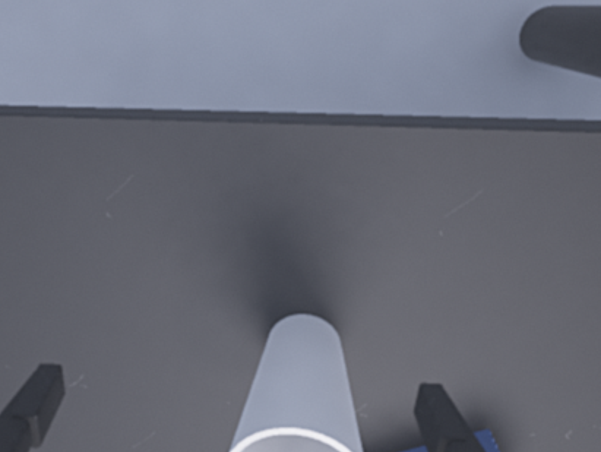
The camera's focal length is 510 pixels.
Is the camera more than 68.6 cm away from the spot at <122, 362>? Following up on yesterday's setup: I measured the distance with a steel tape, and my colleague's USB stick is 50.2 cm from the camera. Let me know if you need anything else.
no

